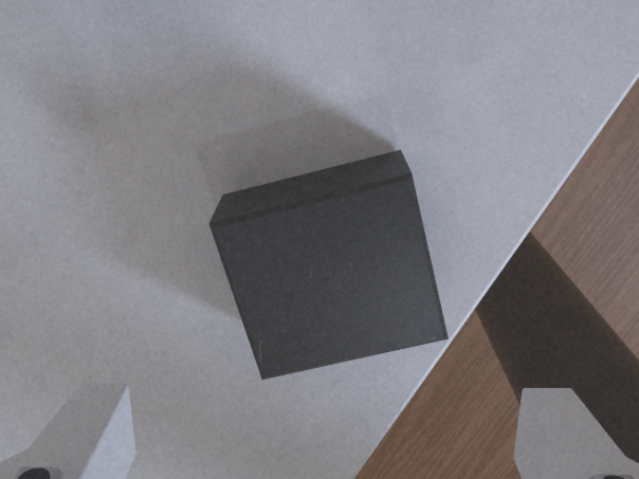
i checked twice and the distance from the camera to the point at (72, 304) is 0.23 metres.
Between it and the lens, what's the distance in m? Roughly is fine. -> 0.23 metres.
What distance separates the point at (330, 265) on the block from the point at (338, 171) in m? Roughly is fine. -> 0.03 metres.
